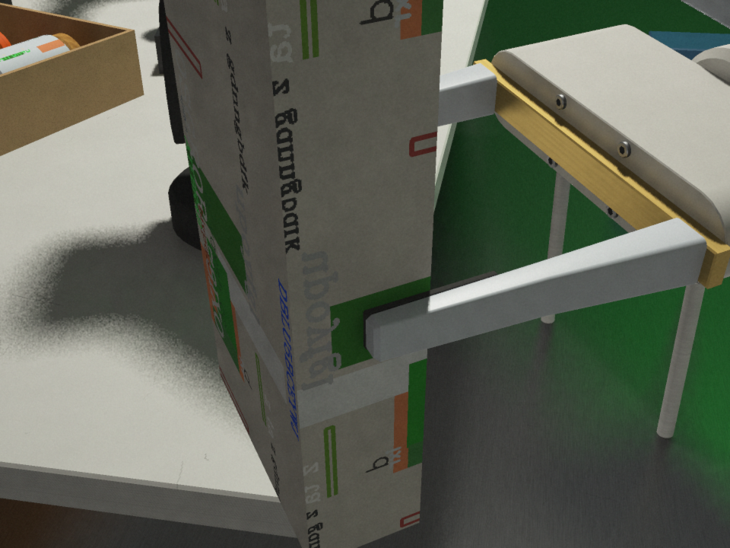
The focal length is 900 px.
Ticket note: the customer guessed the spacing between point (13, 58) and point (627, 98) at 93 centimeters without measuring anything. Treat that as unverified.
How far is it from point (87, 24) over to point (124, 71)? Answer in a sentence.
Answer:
I get 8 centimeters.
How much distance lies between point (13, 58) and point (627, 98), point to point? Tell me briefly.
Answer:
Roughly 81.2 centimeters.
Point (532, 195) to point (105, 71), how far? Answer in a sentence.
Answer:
That's roughly 156 centimeters.
